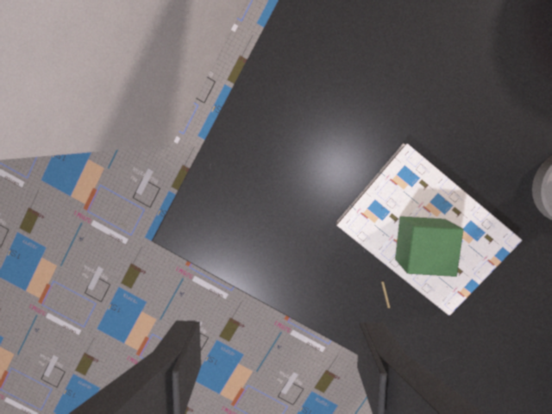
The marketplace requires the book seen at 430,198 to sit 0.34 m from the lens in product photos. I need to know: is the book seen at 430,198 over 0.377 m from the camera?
Yep

